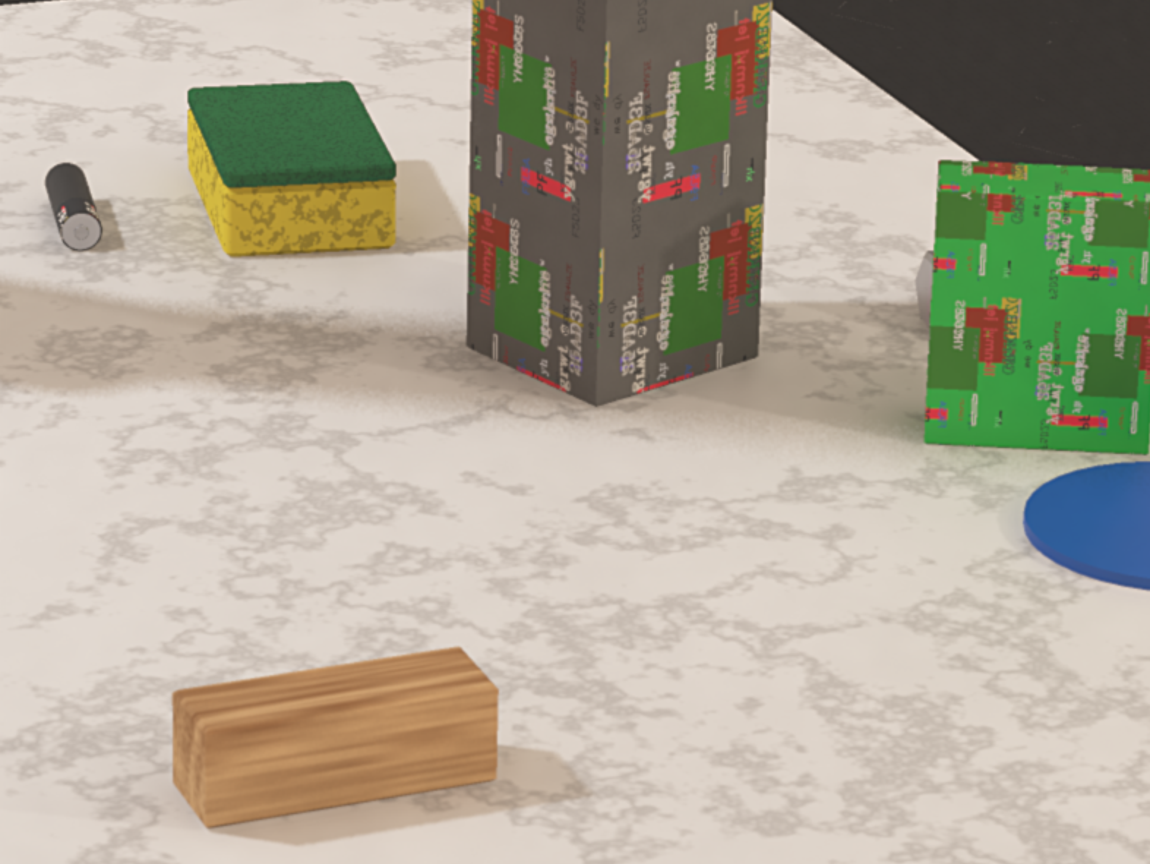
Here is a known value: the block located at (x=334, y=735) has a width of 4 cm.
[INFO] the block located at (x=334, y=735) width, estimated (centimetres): 4
